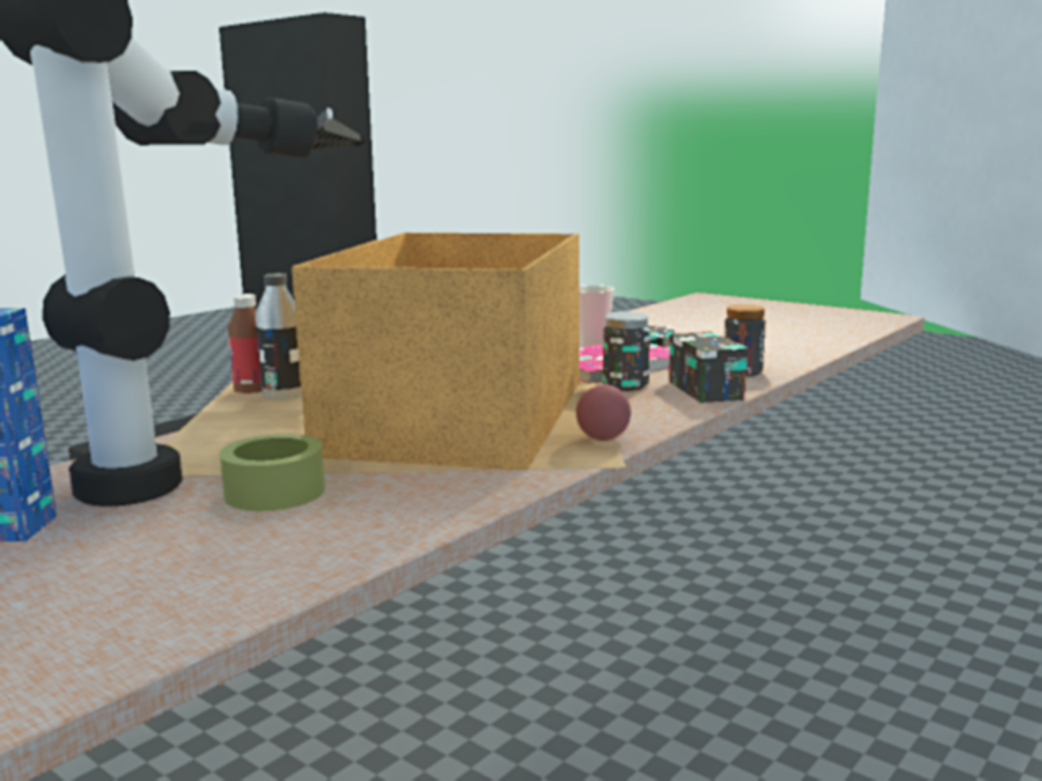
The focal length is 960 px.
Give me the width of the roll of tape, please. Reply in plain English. The physical width of the roll of tape comes out to 9.8 cm.
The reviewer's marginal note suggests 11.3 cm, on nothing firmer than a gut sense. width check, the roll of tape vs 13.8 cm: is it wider No
